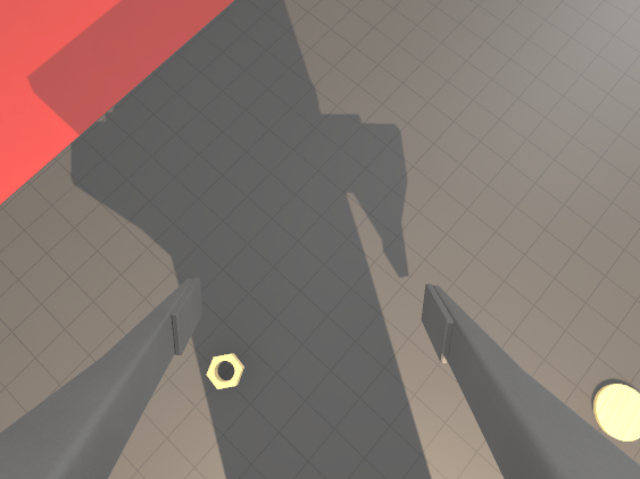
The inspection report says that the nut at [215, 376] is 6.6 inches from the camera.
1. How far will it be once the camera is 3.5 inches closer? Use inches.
It works out to 3.1 inches.
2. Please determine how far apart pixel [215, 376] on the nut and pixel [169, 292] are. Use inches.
1.6 inches
